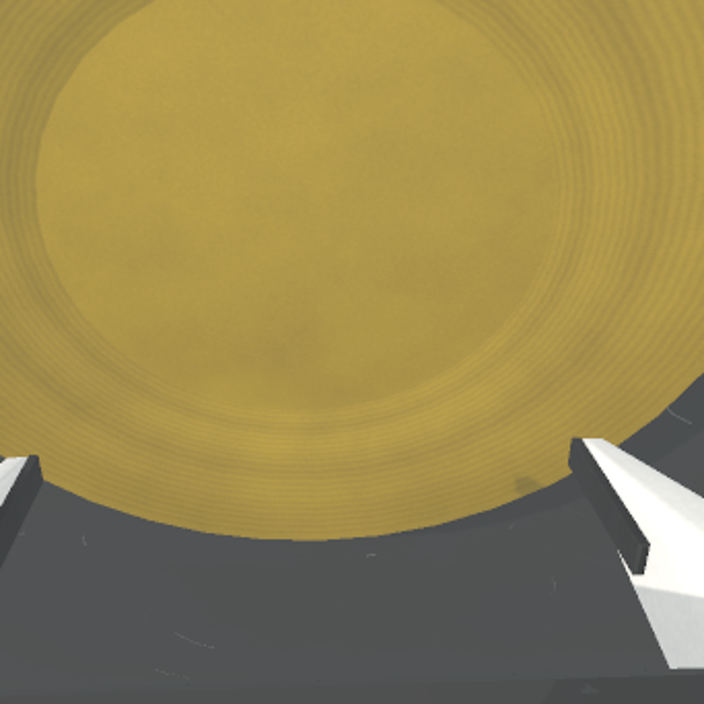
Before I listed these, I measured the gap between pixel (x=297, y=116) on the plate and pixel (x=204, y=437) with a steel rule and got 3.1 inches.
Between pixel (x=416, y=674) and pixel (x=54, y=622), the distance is 5 inches.
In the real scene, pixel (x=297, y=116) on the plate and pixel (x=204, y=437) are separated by 3.1 inches, point to point.
